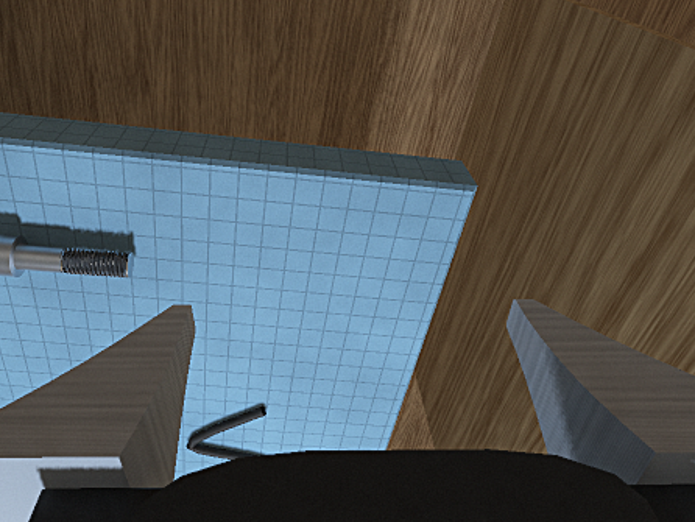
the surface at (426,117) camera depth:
115.6 centimeters
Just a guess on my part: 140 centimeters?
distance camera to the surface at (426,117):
115.6 centimeters
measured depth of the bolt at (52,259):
21.5 centimeters
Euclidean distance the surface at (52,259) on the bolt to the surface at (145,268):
4.1 centimeters
